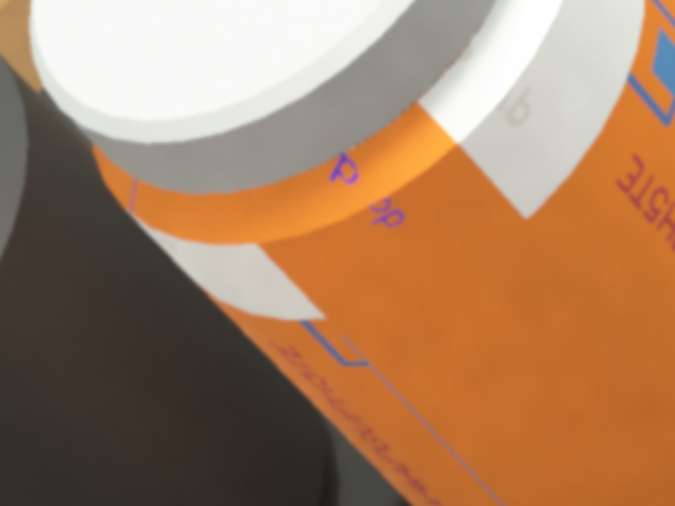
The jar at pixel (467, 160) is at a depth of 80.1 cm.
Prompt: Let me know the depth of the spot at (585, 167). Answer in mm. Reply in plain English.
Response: 813 millimetres from the camera.

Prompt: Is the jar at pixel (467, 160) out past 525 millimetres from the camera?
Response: Yep

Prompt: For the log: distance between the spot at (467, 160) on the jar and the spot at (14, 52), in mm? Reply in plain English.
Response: I get 2029 millimetres.

